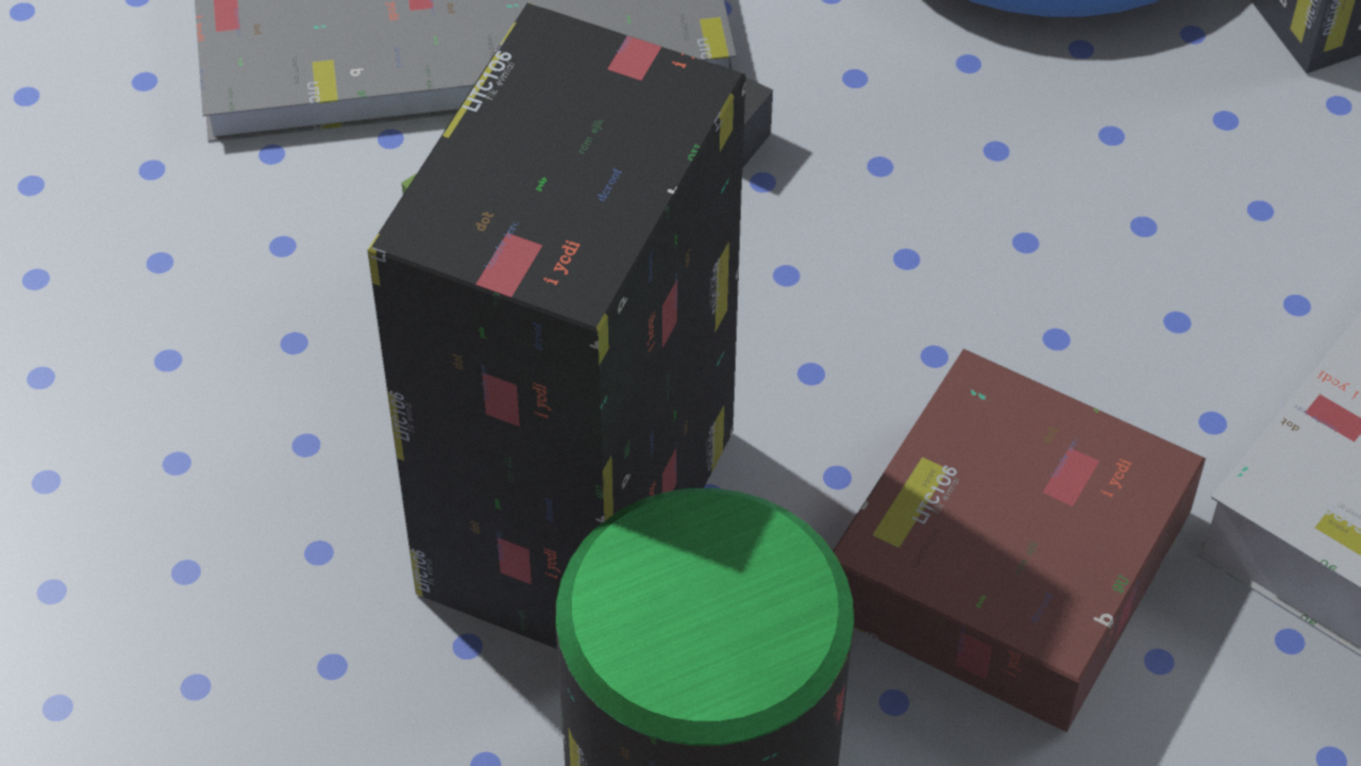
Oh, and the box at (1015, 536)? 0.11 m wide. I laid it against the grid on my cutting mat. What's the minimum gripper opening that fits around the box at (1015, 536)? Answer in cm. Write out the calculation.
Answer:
True size ≈ 11.0 cm (given)
So the width is 11.0 cm.
